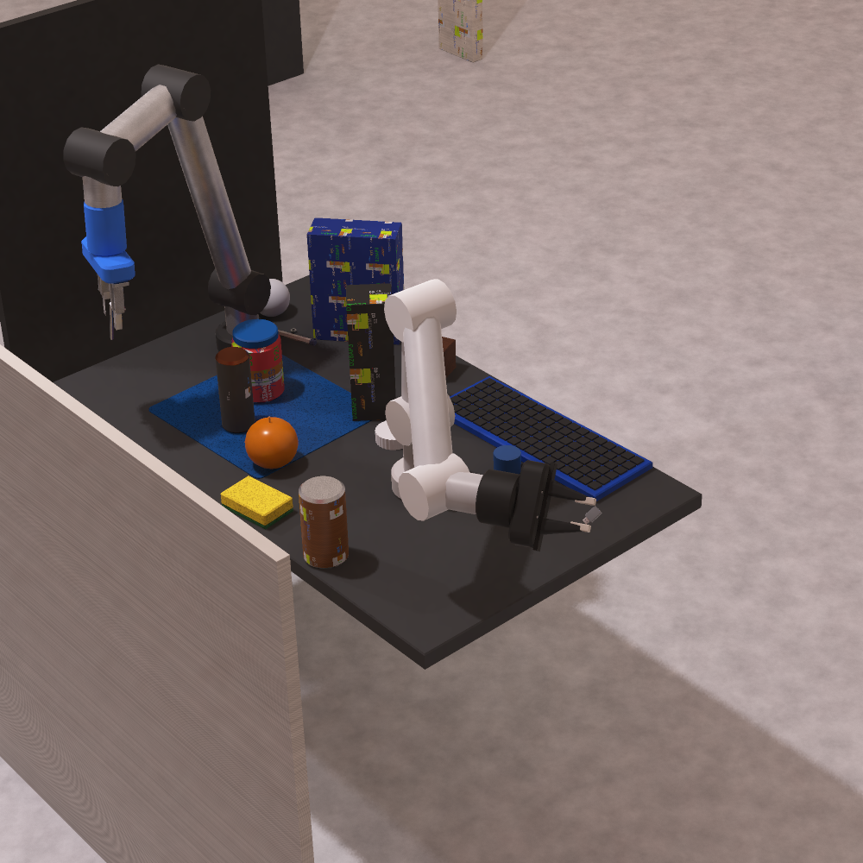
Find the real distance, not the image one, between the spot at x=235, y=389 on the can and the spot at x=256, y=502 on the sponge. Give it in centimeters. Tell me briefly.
About 24 centimeters apart.
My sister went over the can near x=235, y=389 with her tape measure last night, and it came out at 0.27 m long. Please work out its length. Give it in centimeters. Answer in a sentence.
It's 27 centimeters long.
